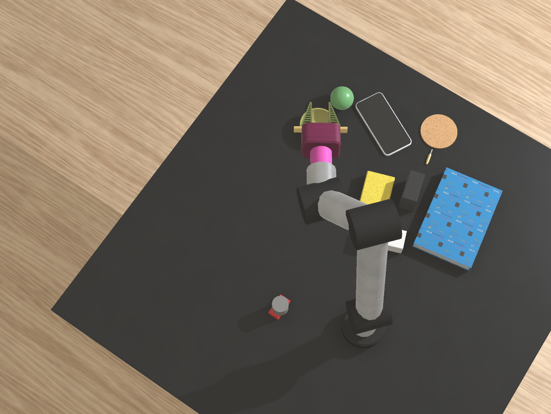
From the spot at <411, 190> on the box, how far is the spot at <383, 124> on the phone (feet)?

0.7ft

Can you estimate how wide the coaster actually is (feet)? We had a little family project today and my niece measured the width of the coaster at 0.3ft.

0.3ft

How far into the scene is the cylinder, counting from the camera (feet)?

6.8ft

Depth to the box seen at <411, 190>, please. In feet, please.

7.1ft

